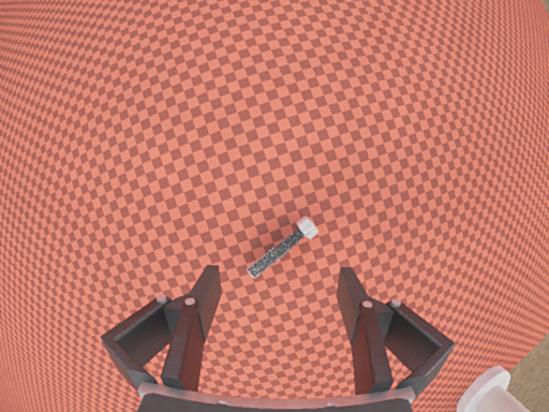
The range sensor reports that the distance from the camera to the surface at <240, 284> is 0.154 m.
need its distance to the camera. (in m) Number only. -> 0.154
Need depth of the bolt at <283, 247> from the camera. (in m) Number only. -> 0.145
